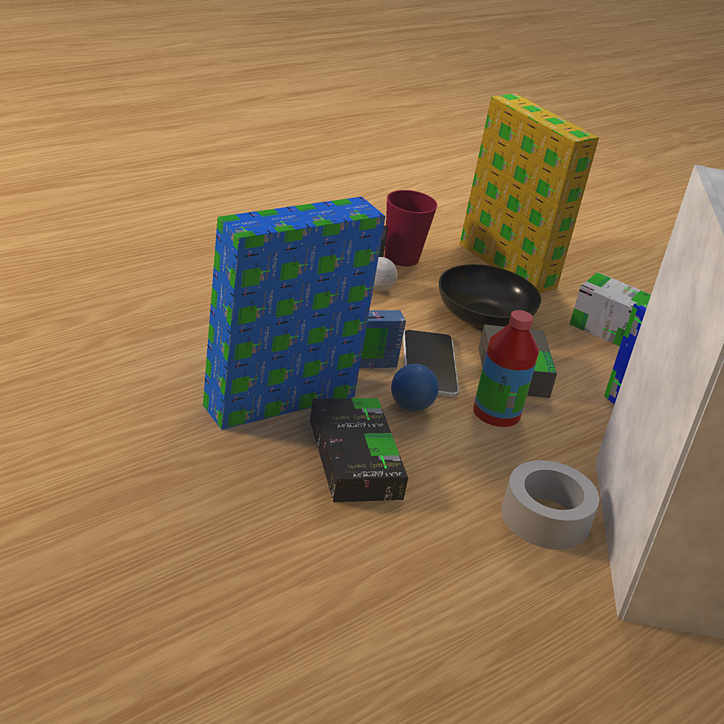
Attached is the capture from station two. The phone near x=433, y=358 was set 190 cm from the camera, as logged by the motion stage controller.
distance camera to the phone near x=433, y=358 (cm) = 190
